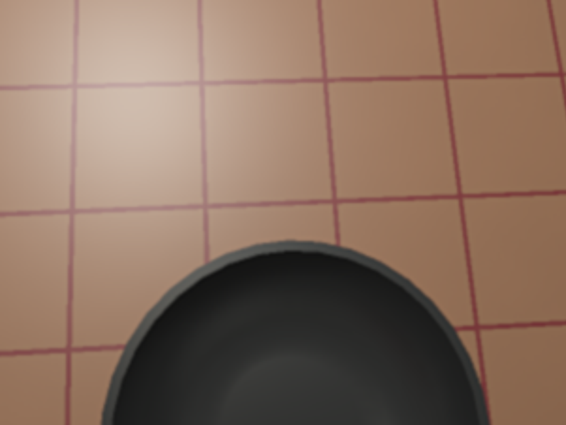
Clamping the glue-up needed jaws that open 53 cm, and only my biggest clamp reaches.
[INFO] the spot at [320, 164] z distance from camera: 27 cm.
